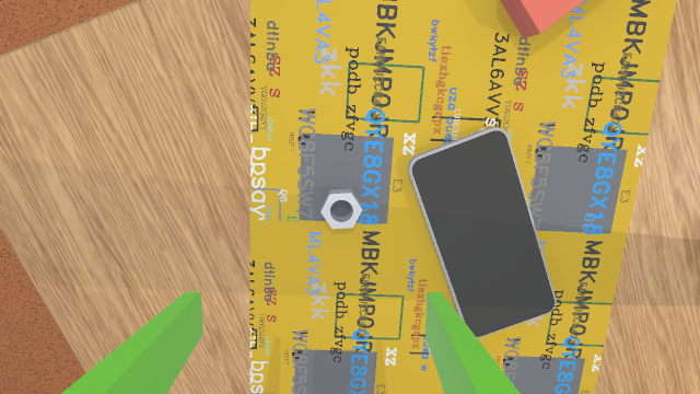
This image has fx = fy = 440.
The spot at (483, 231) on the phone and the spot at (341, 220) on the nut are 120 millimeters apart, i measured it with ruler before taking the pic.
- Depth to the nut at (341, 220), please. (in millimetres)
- 359 millimeters
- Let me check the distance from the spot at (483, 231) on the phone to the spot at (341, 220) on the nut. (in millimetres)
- 120 millimeters
